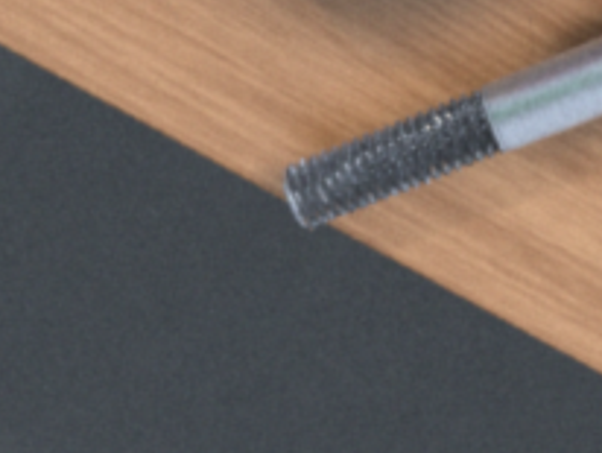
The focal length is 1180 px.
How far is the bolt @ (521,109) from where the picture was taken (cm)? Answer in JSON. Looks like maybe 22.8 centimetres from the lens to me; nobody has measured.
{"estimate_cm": 30.7}
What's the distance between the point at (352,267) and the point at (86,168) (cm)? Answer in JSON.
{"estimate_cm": 26.8}
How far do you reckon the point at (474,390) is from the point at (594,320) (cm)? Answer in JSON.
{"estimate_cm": 86.6}
